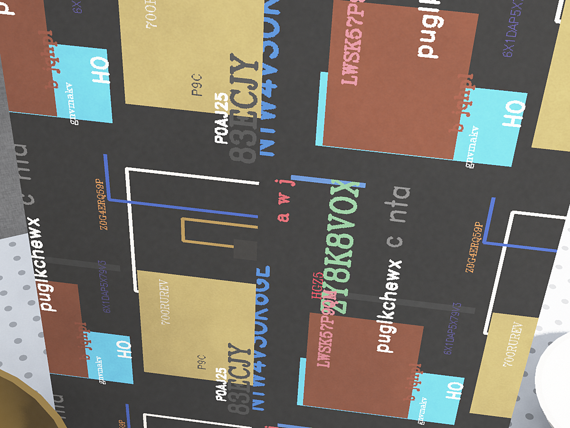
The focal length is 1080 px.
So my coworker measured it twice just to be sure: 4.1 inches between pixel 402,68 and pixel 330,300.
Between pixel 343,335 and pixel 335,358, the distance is 0.5 inches.
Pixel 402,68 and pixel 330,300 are 4.1 inches apart.
